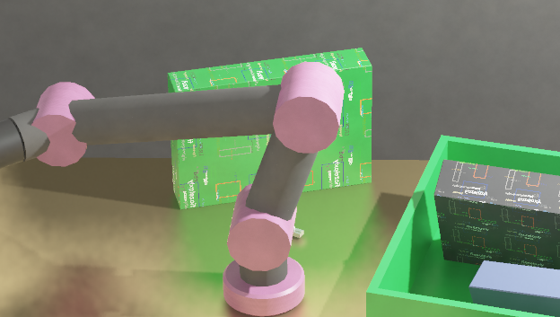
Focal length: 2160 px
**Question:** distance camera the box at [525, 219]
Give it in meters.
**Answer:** 2.84 m

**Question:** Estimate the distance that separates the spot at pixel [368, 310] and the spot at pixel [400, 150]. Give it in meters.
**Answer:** 0.84 m

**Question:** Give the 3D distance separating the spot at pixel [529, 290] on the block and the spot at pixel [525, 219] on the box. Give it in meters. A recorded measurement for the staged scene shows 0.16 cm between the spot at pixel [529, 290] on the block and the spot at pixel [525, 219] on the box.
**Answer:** I think there's been a mix-up: it looks like 0.16 m, not 0.16 cm.

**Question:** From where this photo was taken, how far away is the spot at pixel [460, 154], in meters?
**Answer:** 3.04 m

